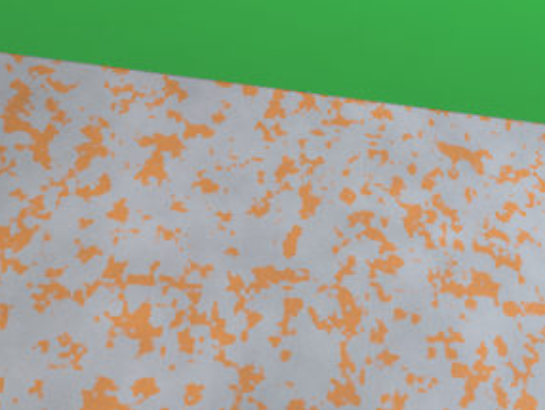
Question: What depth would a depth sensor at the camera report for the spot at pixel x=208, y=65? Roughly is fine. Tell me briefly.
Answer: Estimated at 35 in.

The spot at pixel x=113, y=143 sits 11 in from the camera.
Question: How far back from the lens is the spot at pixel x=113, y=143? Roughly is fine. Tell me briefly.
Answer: The depth is 11 in.

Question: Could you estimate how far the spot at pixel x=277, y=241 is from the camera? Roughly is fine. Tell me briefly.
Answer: The camera is 11 in from the spot at pixel x=277, y=241.

